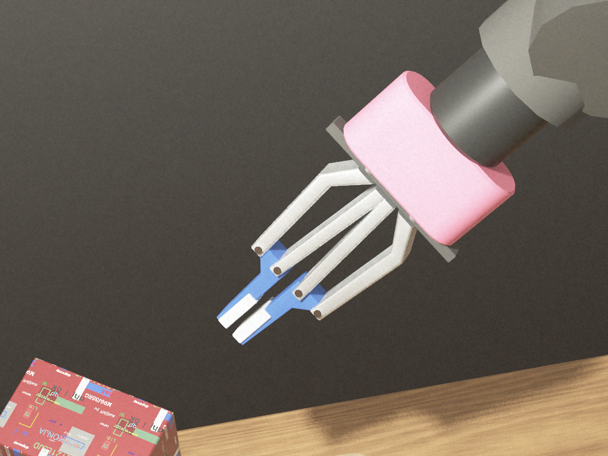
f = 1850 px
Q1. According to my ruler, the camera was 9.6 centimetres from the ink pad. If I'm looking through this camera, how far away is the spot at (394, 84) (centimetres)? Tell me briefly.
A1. About 94.4 centimeters from the camera.

